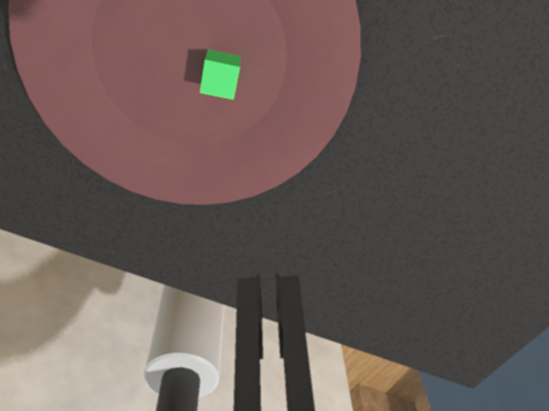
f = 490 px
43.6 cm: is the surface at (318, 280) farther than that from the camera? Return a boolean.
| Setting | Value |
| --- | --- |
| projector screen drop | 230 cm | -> True
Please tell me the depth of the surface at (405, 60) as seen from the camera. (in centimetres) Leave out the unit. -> 38.6
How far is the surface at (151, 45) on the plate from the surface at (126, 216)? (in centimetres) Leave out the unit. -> 17.1
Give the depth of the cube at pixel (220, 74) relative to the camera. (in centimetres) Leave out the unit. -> 35.7
